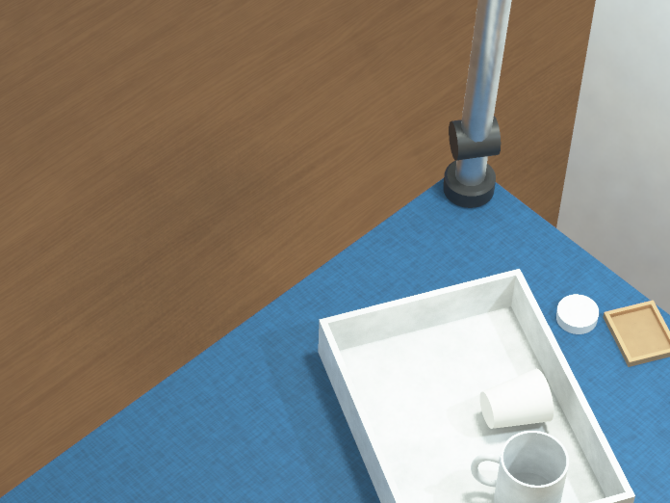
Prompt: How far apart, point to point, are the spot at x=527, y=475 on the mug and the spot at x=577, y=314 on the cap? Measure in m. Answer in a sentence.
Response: The straight-line distance between the spot at x=527, y=475 on the mug and the spot at x=577, y=314 on the cap is 0.28 m.

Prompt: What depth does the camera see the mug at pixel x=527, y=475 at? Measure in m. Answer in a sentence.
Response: In camera coordinates, the mug at pixel x=527, y=475 has a depth of 2.74 m.

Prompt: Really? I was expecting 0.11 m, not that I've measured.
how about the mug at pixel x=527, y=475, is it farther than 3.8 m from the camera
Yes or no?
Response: no

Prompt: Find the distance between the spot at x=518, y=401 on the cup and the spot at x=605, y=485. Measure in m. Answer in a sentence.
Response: A straight line from the spot at x=518, y=401 on the cup to the spot at x=605, y=485 would be 0.16 m long.

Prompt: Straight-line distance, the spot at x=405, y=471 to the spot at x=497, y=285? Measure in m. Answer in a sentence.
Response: The vector from the spot at x=405, y=471 to the spot at x=497, y=285 has a length of 0.31 m.

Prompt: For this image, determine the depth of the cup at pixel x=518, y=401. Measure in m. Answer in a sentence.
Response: Seen from the camera, the cup at pixel x=518, y=401 lies at a depth of 2.74 m.

